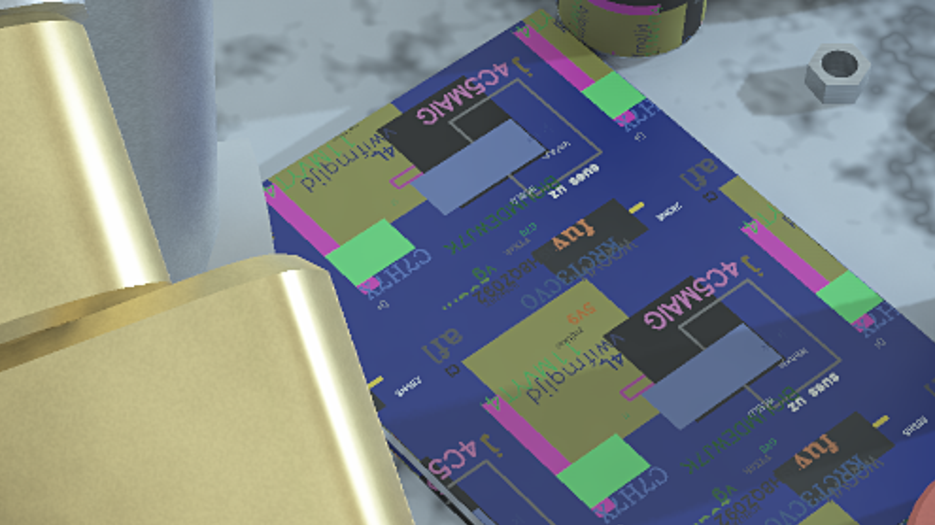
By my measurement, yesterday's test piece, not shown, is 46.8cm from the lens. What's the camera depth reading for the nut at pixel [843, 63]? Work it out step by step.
Actual size ≈ 2.1 cm
Endpoints: (807, 73), (867, 73)
Apparent size = 867 − 807 = 60 px
Focal length ≈ 3080 px
Depth = focal length × actual size / apparent size = 3080 × 2.1 / 60 = 107.8 cm
